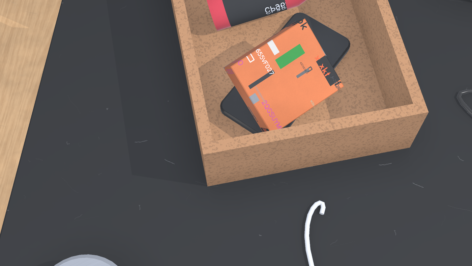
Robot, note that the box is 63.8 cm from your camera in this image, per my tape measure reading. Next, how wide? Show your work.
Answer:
Depth = 63.8 cm (from the question)
Edges: (245, 102), (323, 52)
Span in pixels = √((323 − 245)² + (102 − 52)²) = 93 px
Focal length ≈ 680 px
Actual span = depth × span in pixels / focal length = 63.8 × 93 / 680 = 8.7 cm
